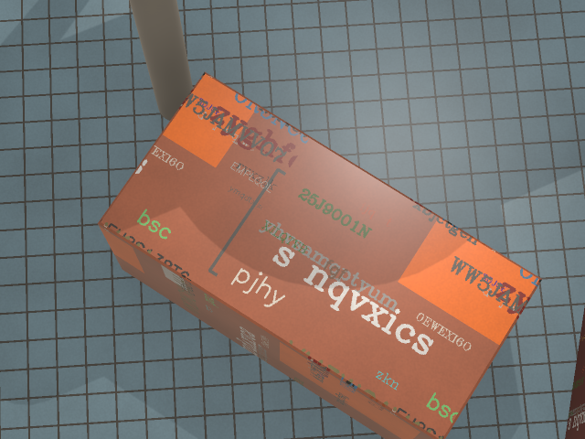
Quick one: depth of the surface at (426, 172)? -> 0.515 m
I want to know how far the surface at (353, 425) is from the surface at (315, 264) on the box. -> 0.086 m
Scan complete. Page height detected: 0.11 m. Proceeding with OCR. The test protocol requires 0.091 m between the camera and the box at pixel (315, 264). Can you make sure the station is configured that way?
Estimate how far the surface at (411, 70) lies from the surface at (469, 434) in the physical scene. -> 0.145 m
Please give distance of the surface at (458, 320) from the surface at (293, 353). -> 0.055 m
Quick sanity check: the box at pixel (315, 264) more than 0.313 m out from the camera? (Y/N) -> Y
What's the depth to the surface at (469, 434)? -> 0.489 m
